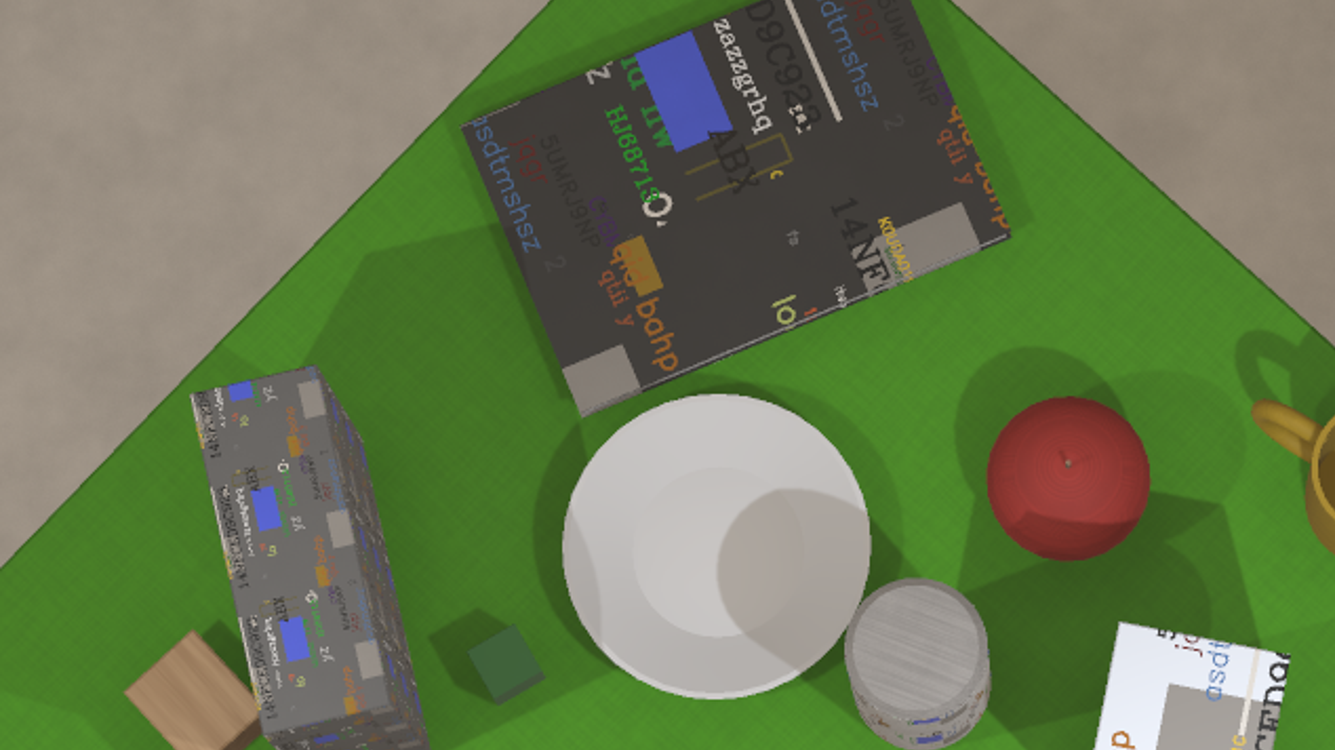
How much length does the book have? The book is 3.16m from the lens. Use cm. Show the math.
Distance = 316.0 cm (from the question)
Endpoints: (522, 271), (948, 92)
Span in the image = √((948 − 522)² + (271 − 92)²) = 462 px
Focal length ≈ 6540 px
Real span = distance × span in the image / focal length = 316.0 × 462 / 6540 = 22.3 cm
